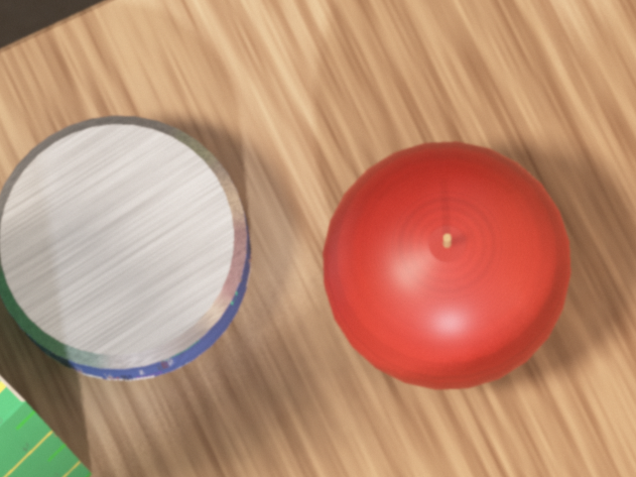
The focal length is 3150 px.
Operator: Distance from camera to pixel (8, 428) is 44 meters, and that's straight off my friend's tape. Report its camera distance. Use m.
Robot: It looks closer to 0.892 meters, so I'd double-check that 44 meters.
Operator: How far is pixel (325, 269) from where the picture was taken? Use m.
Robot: 1.02 meters
